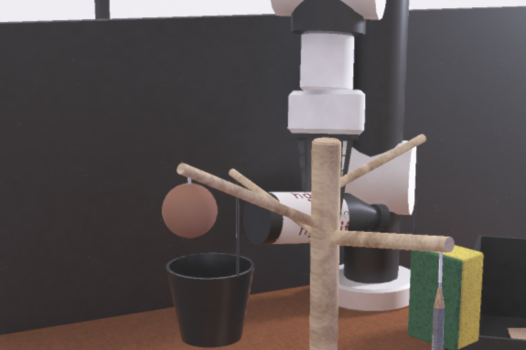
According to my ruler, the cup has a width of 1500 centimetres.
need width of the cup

1500 centimetres can't be right. It looks like about 7.3 centimetres.

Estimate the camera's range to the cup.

113.2 centimetres

